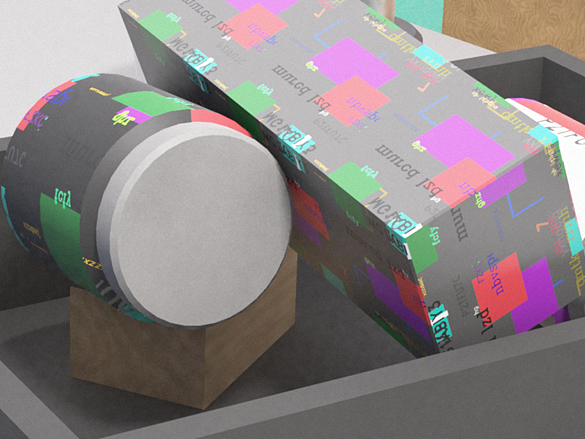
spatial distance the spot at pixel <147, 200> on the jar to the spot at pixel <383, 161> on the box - 3.3 in
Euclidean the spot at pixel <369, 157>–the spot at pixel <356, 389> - 3.5 in
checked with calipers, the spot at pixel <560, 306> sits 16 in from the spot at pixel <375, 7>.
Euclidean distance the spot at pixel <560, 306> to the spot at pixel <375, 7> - 16 in
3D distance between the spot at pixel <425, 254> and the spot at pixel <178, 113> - 4.3 in
